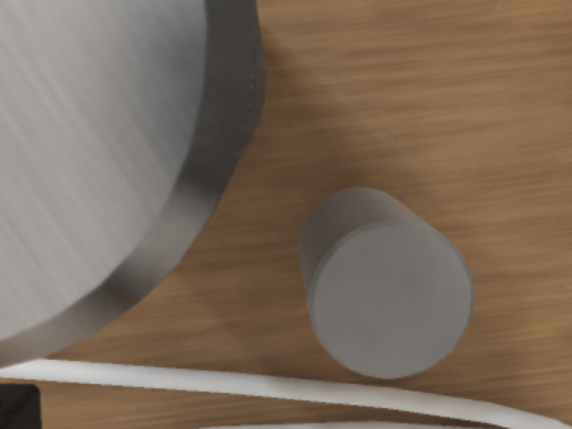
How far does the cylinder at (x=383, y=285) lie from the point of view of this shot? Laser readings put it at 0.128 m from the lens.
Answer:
0.128 m
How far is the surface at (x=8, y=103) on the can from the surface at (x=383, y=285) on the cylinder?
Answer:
0.092 m
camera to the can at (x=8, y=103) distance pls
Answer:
0.051 m
